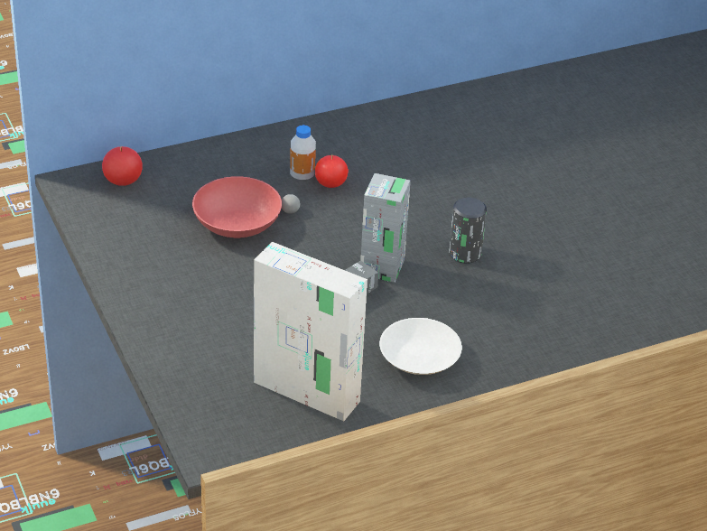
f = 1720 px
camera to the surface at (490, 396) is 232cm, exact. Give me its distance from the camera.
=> 232cm
